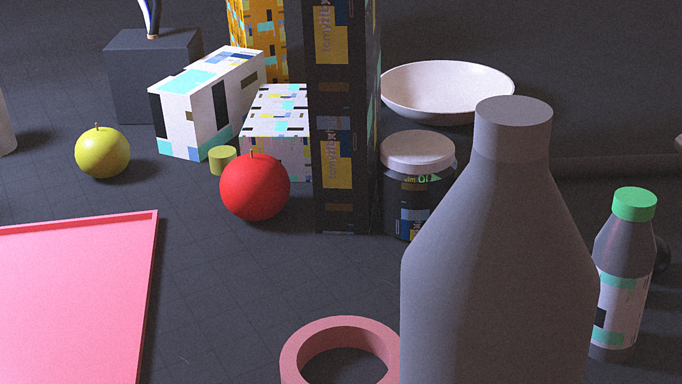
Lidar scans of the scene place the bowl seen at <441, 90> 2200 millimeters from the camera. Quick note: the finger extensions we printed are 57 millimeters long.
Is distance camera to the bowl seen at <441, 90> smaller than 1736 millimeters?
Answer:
Nope.
